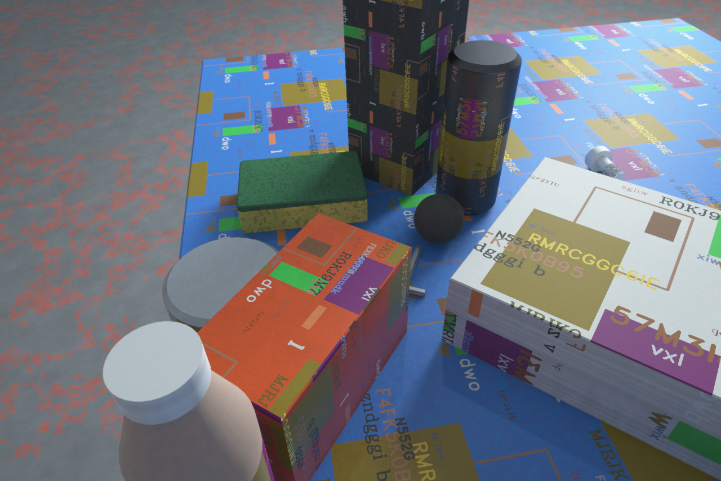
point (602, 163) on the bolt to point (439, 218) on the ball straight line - 189 millimeters
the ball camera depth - 404 millimeters
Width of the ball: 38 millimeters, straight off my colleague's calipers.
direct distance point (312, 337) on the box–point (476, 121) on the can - 218 millimeters
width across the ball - 38 millimeters
